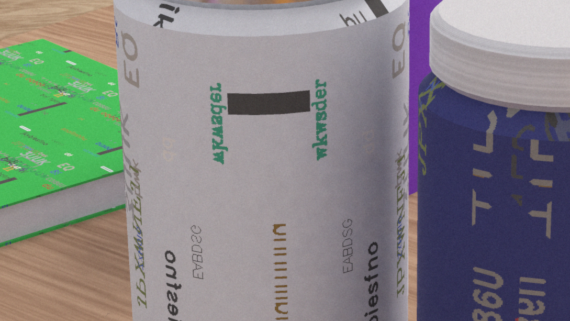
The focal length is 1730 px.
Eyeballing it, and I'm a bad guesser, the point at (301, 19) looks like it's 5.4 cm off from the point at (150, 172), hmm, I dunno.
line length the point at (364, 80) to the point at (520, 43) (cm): 6
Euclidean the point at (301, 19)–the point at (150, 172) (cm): 5.9
